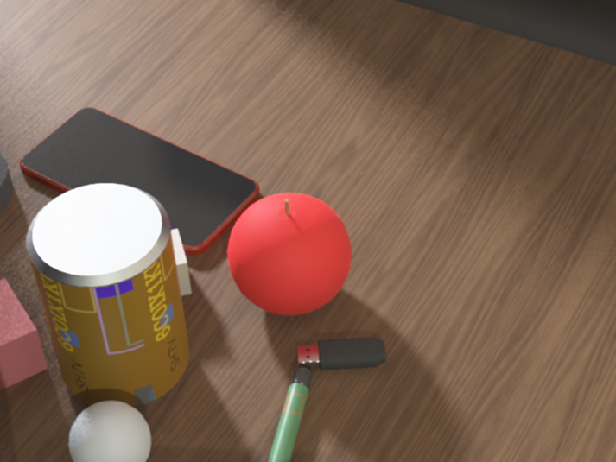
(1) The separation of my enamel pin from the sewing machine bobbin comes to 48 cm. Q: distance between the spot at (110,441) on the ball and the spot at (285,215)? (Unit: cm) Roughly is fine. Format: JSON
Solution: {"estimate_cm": 16}
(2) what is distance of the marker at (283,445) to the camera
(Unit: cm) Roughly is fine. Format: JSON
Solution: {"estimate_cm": 67}
